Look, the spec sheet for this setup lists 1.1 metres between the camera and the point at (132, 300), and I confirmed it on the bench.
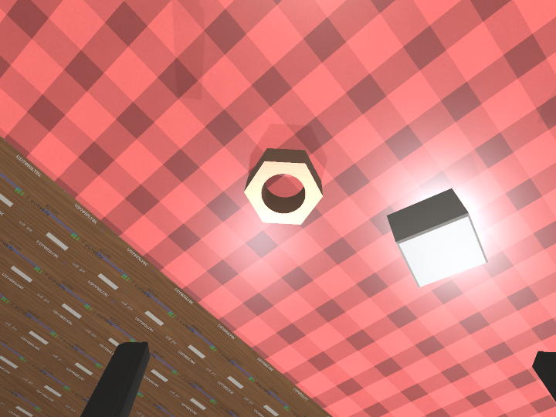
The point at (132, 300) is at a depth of 1.1 metres.
